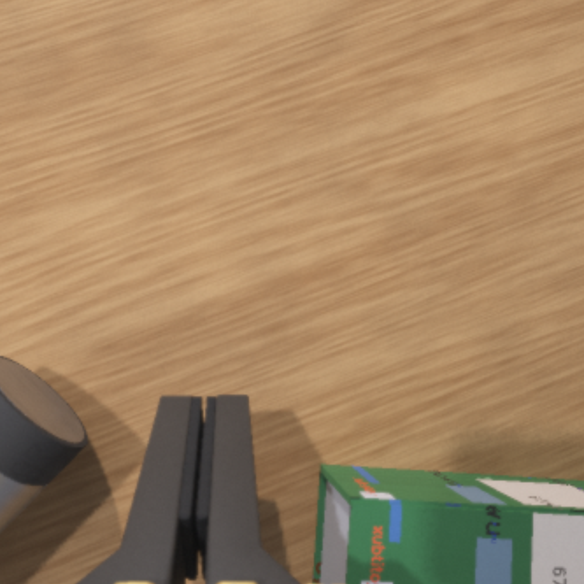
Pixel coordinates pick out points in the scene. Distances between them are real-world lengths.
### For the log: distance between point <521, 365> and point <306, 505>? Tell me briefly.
roughly 7.8 cm

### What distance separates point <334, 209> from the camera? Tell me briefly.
Roughly 15.4 cm.

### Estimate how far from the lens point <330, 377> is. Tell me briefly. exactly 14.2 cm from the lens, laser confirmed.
The depth is 14.2 cm.

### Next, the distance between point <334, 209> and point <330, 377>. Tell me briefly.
Straight line: 4.8 cm.

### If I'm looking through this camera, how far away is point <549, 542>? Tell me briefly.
That's 11.7 cm.

